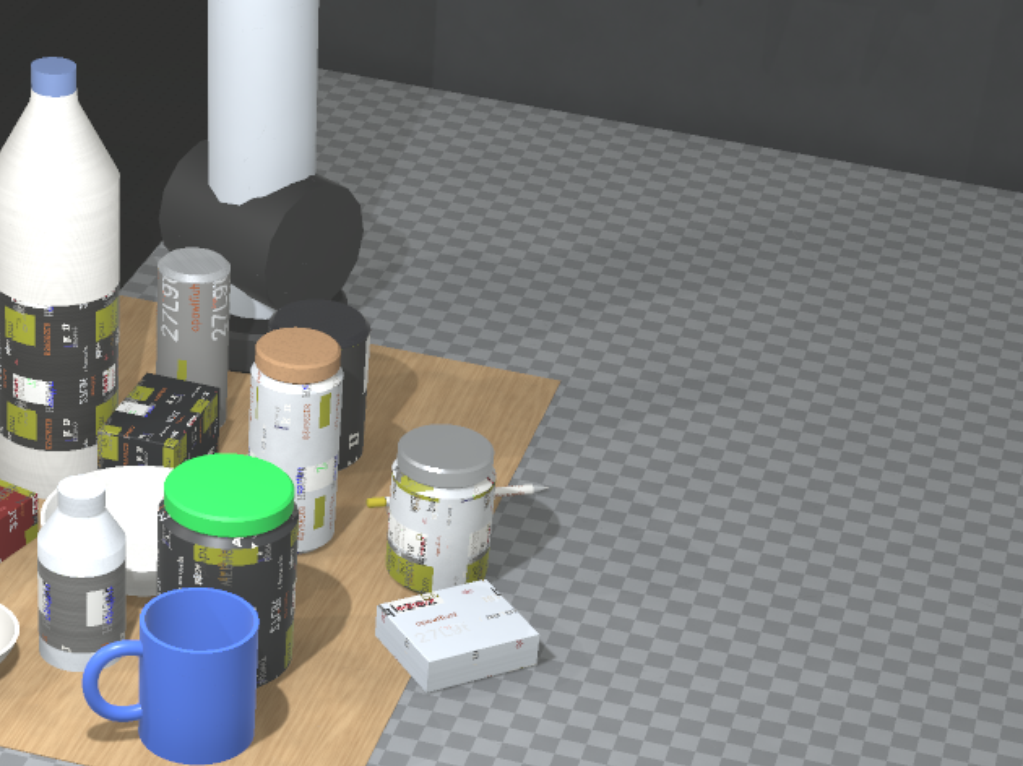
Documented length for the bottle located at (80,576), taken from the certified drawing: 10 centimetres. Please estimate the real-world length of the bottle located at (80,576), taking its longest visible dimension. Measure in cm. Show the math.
Real size = 10.0 cm (as stated)
No estimate is needed, so the answer is 10.0 cm.
